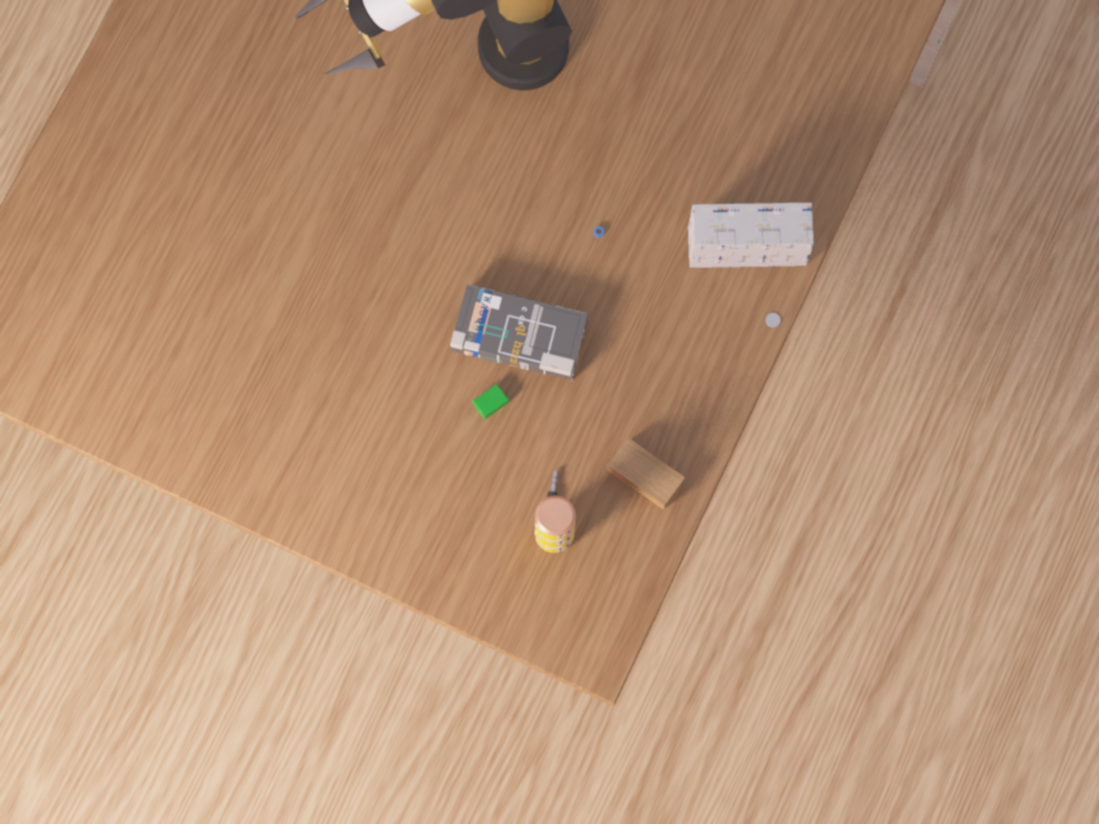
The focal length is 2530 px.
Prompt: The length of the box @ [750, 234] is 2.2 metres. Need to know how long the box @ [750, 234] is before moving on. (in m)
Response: 2.2 metres can't be right. It looks like about 0.17 metres.

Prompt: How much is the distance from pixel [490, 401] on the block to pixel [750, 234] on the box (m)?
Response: 0.42 metres.

